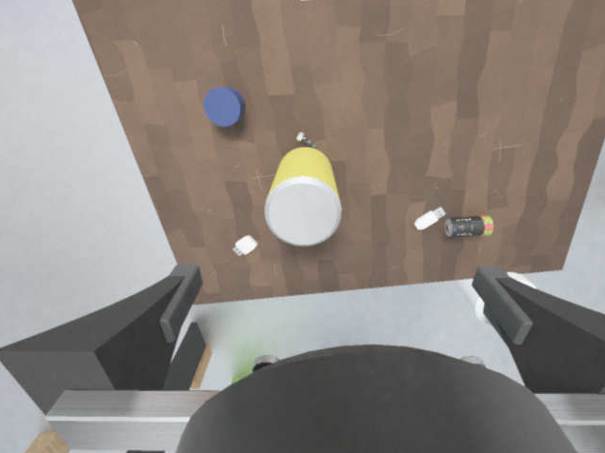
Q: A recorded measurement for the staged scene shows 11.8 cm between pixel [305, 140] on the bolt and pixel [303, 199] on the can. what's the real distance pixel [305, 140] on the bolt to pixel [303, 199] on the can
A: It comes to 11.8 cm.
